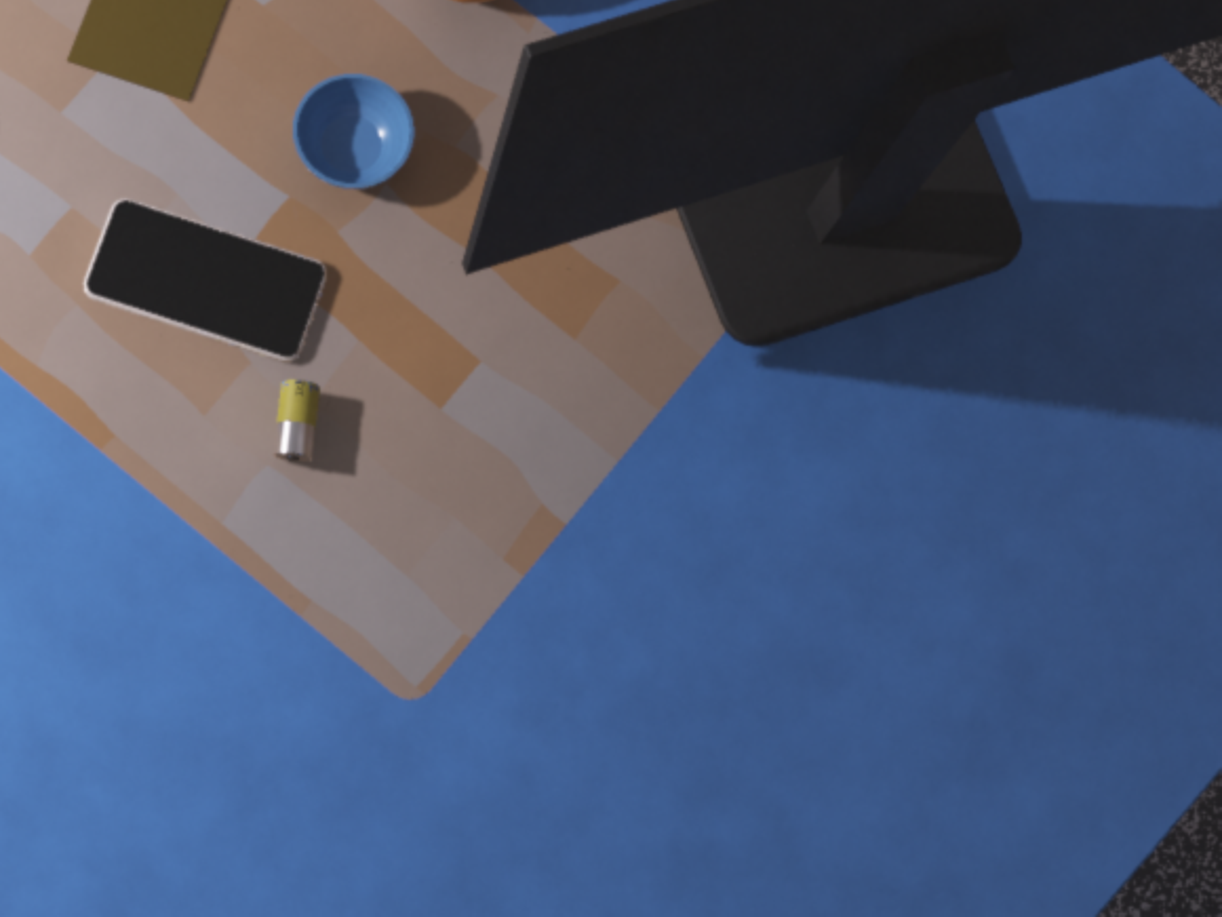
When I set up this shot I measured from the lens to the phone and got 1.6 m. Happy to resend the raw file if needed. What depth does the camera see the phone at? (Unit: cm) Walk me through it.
Depth = 160.0 cm, as given
No estimate is needed, so the answer is 160.0 cm.
